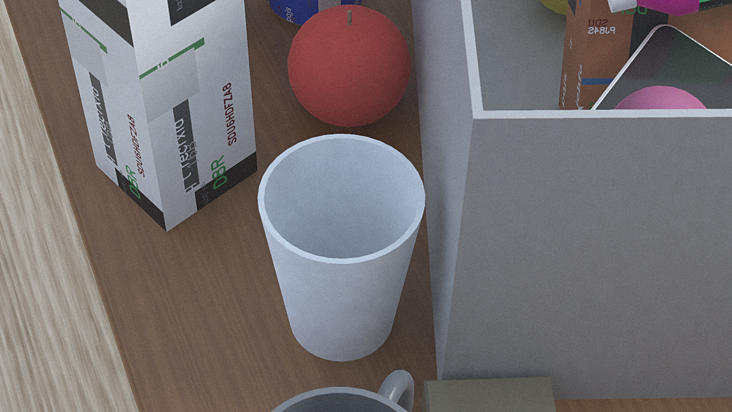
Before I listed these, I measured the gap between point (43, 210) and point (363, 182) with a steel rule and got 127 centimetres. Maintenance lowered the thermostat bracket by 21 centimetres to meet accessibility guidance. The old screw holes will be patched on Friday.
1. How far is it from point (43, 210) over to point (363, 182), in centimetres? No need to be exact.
127 centimetres
